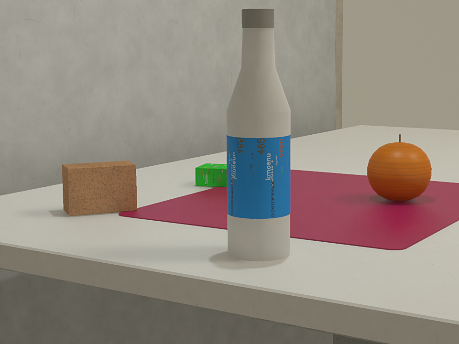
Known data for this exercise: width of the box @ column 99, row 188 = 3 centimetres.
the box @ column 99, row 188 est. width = 3 centimetres
